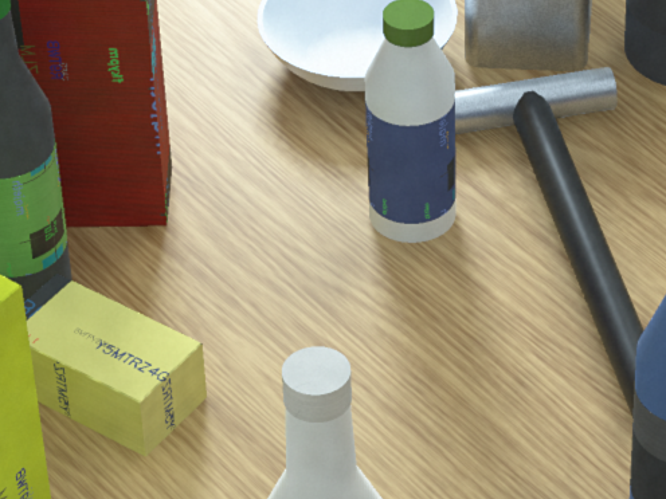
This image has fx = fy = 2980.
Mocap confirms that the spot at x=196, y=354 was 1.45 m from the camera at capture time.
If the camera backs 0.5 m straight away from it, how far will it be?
1.95 m
